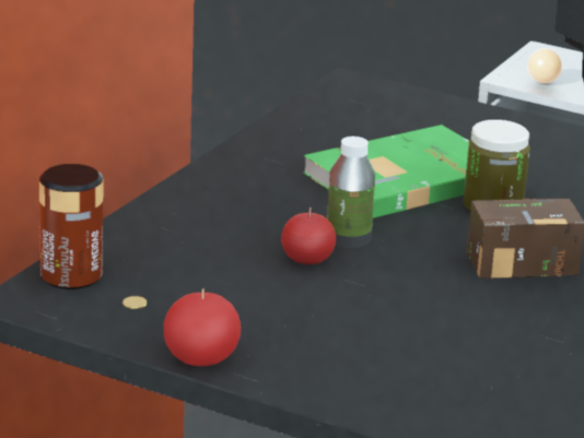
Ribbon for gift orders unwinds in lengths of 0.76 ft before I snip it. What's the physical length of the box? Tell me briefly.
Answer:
The overall length of the box works out to 0.4 ft.
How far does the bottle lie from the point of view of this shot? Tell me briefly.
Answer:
Seen from the camera, the bottle lies at a depth of 6.7 ft.
